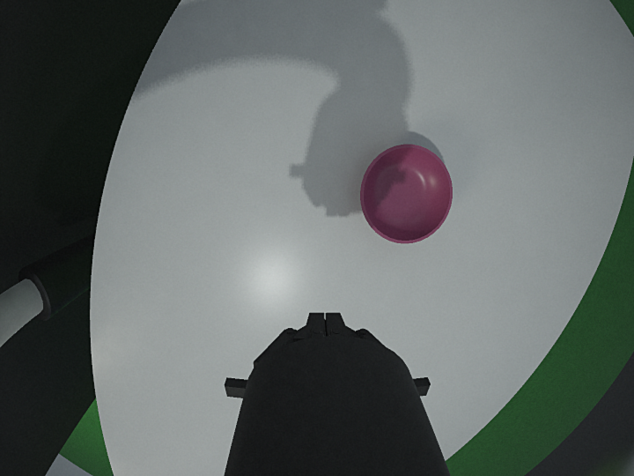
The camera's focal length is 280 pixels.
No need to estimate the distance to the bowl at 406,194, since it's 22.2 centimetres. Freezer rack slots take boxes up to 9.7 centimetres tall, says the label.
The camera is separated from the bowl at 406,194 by 22.2 centimetres.
